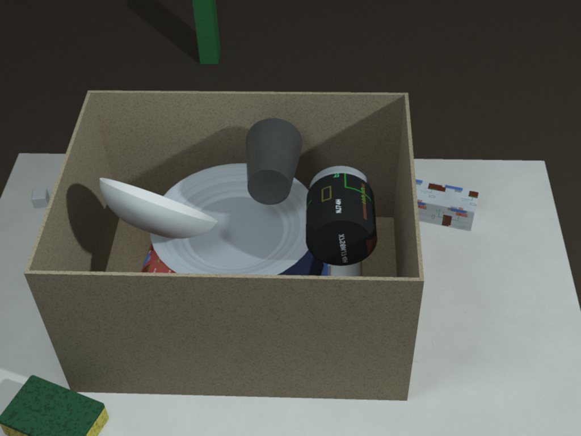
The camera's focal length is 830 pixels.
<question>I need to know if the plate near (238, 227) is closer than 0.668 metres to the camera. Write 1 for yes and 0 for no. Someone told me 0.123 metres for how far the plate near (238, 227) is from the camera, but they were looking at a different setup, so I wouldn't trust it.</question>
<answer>0</answer>
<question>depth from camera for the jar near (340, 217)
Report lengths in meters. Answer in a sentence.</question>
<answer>In camera coordinates, the jar near (340, 217) has a depth of 0.89 metres.</answer>
